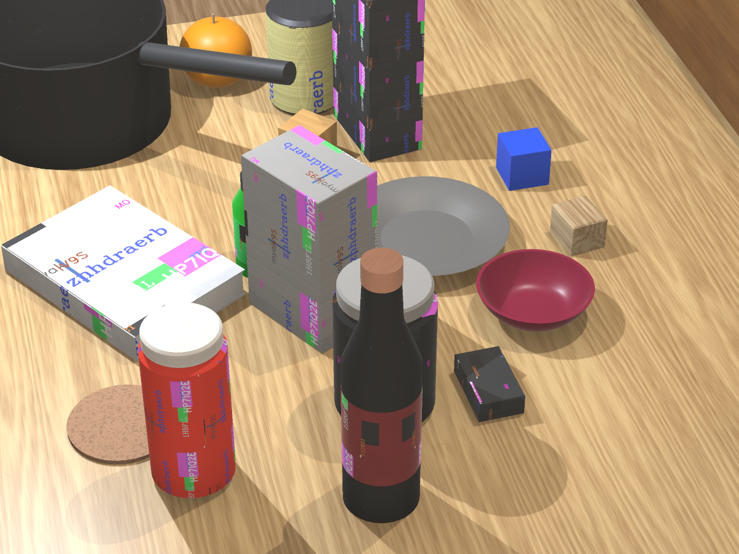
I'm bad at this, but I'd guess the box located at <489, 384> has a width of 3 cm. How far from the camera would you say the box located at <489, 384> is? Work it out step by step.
True size ≈ 4.3 cm
Endpoints: (465, 395), (512, 372)
Size in the image = sqrt((512 - 465)^2 + (395 - 372)^2) = 52 px
Focal length ≈ 1760 px
Depth = focal length * true size / size in the image = 1760 * 4.3 / 52 = 145.5 cm
